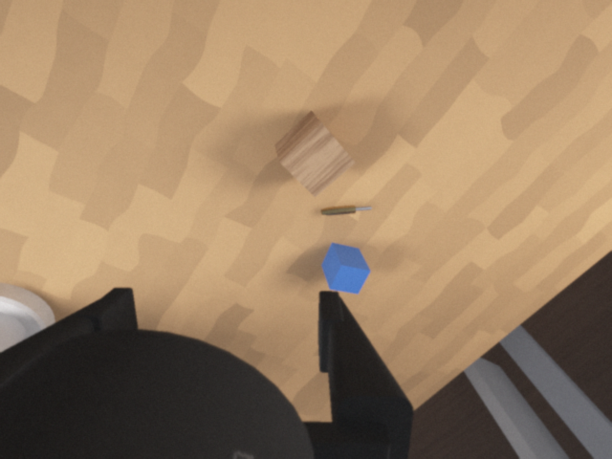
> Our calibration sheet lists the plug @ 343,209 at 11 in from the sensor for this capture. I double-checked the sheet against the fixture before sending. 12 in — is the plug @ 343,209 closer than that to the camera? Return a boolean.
true
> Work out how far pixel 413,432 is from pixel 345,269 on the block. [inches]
78 in
